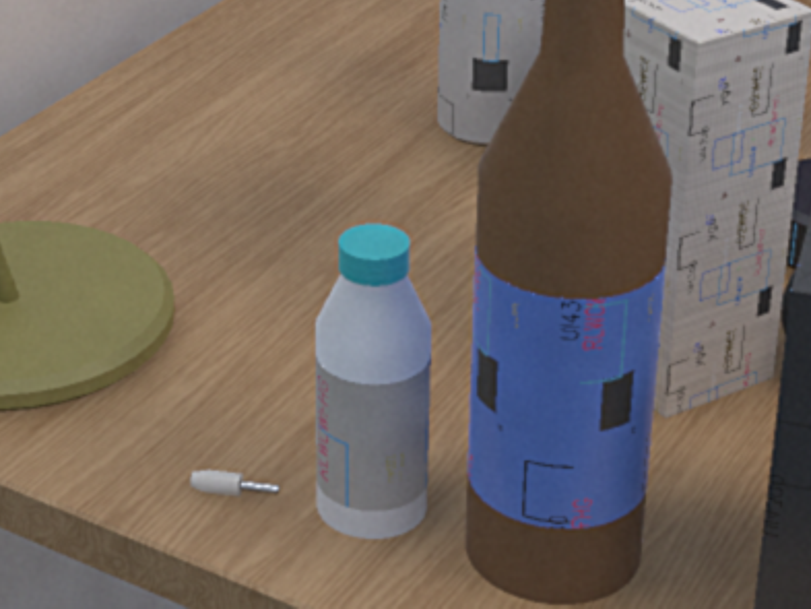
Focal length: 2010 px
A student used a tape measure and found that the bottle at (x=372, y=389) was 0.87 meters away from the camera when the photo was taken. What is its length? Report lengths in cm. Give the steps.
Depth ≈ 87.0 cm (your figure)
Edge pixels: (373, 226), (373, 537)
Size in the image = 537 − 226 = 311 px
Actual size = depth × size in the image / focal length = 87.0 × 311 / 2010 = 13.5 cm
